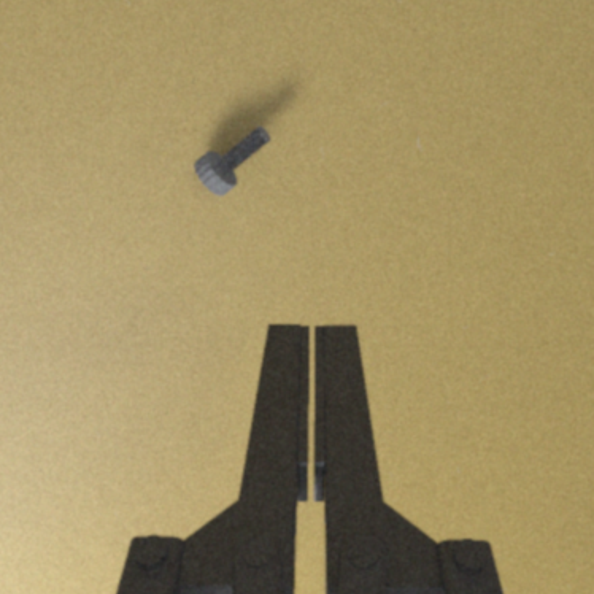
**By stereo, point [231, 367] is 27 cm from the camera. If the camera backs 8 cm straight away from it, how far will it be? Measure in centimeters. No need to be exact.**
Going by the figure you gave, it's 35 cm.

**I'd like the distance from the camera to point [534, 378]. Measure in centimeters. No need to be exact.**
27 cm from the camera.

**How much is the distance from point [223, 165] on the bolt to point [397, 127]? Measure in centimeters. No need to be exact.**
6 cm

